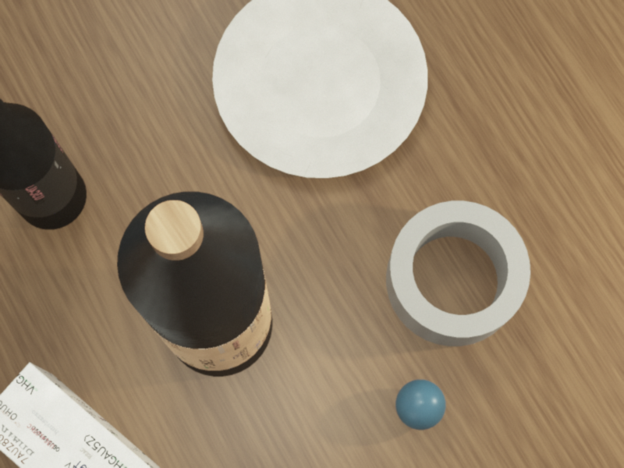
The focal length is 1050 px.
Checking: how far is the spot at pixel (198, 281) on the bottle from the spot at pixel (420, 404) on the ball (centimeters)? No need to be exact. About 28 centimetres, straight-line.
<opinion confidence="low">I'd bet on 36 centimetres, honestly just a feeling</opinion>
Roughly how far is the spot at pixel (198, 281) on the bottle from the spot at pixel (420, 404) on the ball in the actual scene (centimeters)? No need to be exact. approx 28 centimetres
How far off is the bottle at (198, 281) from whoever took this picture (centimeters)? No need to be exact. Depth: 60 centimetres.
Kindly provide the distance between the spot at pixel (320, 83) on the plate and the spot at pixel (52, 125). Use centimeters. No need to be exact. roughly 24 centimetres
